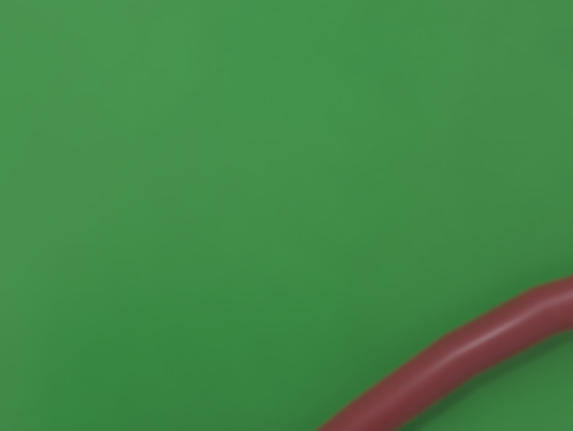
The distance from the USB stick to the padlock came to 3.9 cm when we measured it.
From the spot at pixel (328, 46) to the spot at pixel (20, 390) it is 6.6 cm.
